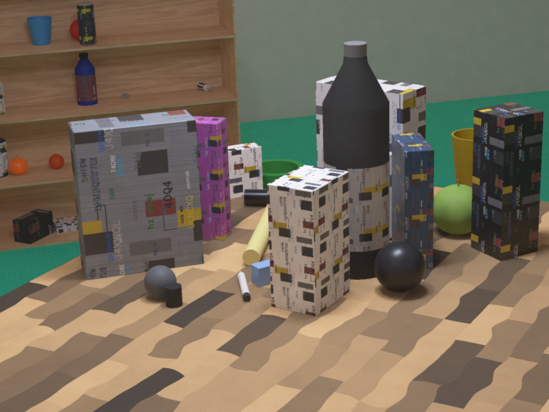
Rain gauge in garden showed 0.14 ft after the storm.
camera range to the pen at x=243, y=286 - 4.9 ft
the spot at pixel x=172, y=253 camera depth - 5.2 ft
